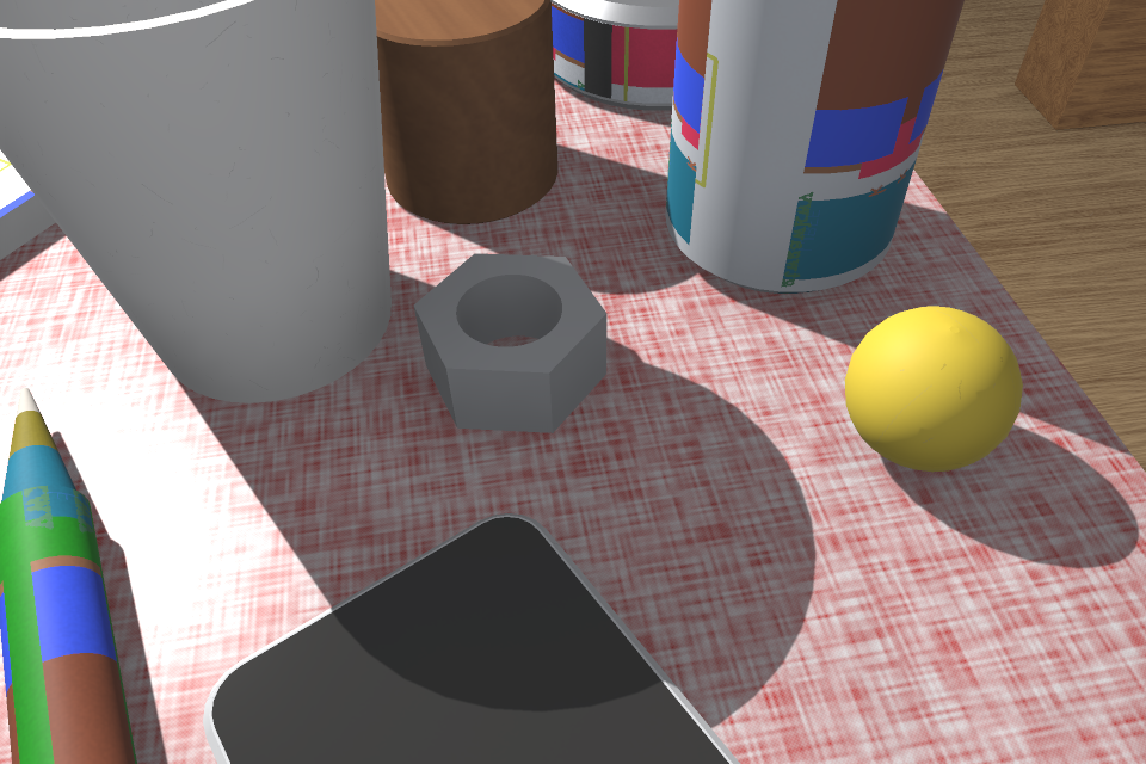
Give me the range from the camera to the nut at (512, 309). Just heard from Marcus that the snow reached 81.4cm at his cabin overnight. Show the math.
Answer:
Real size ≈ 4.2 cm
Edge pixels: (420, 339), (605, 346)
Size in pixels = √((605 - 420)² + (346 - 339)²) = 185 px
Focal length ≈ 900 px
Depth = focal length × real size / size in pixels = 900 × 4.2 / 185 = 20.4 cm
